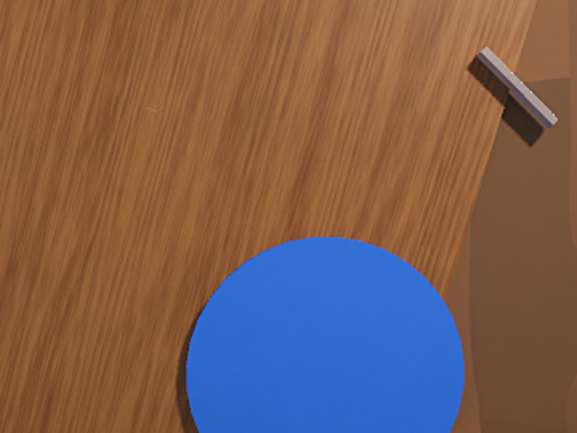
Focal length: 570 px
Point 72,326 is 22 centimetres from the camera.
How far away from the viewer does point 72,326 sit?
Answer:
No need to estimate: it's 22 centimetres.
